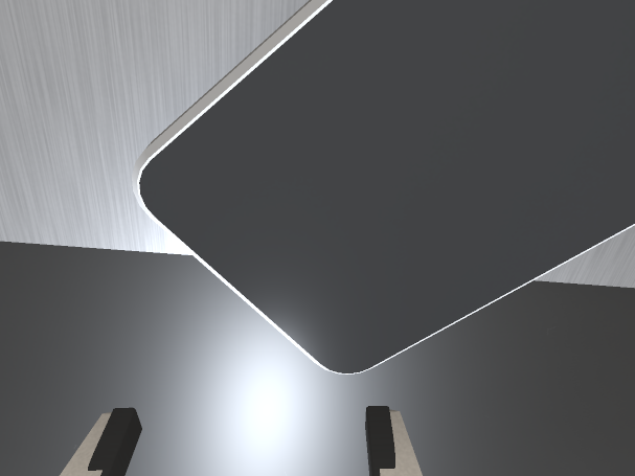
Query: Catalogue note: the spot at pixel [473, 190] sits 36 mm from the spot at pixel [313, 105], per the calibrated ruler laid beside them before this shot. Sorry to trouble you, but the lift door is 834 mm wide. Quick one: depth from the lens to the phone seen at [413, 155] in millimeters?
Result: Depth: 87 mm.
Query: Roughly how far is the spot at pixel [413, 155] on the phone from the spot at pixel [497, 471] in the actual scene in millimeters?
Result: I get 127 mm.
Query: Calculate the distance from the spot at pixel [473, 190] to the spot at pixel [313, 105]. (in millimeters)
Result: I get 36 mm.
